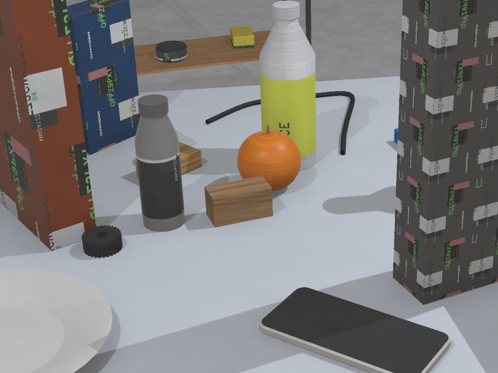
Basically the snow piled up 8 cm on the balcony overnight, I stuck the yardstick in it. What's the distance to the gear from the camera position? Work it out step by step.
True size ≈ 3.9 cm
Edge pixels: (83, 244), (121, 239)
Size in pixels = √((121 - 83)² + (244 - 239)²) = 38 px
Focal length ≈ 970 px
Distance = focal length · true size / size in pixels = 970 · 3.9 / 38 = 99.6 cm
